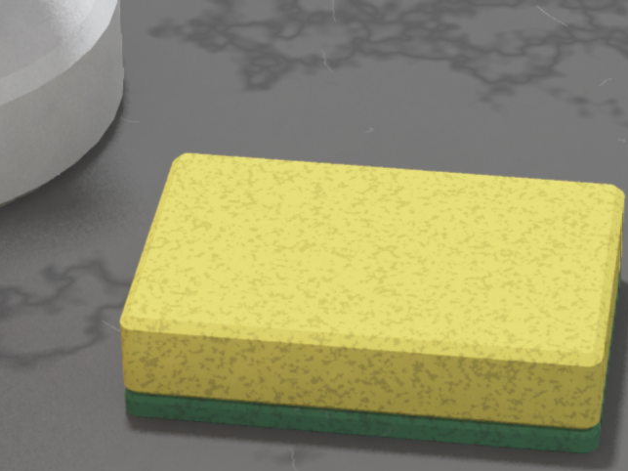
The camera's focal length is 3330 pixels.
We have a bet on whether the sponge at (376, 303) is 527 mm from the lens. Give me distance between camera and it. 720 mm.
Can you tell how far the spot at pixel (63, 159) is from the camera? 803 mm.
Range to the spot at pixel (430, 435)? 721 mm.
